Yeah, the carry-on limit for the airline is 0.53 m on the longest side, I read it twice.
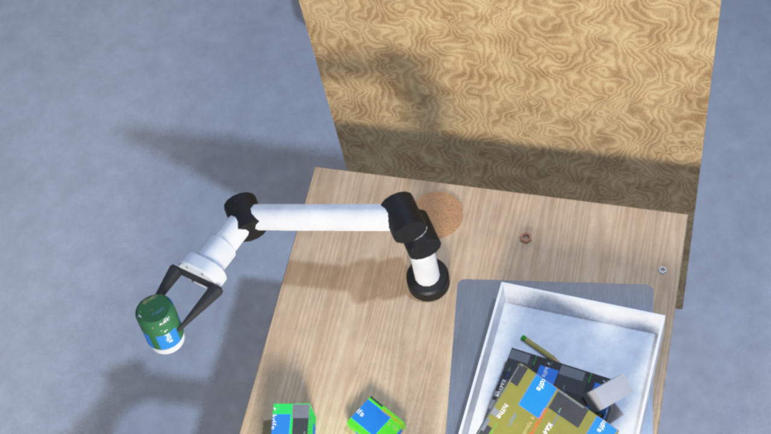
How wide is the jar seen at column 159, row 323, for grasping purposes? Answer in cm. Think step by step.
Distance ≈ 242.3 cm
Opposite edges: (143, 332), (178, 316)
Size in the image = √((178 - 143)² + (332 - 316)²) = 38 px
Focal length ≈ 1430 px
Real size = distance · size in the image / focal length = 242.3 · 38 / 1430 = 6.4 cm
